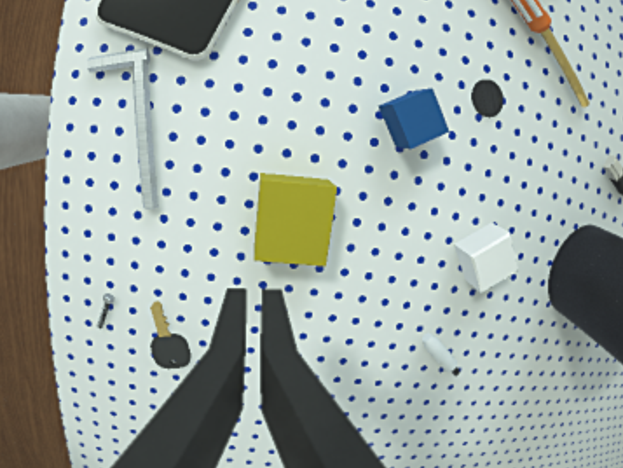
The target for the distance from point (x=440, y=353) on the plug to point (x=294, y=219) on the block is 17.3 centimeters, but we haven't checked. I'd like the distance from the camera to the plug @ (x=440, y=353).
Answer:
Around 24.5 centimeters
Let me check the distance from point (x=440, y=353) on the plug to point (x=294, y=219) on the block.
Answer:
Around 13.9 centimeters
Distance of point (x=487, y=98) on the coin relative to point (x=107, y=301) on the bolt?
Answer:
Around 25.6 centimeters
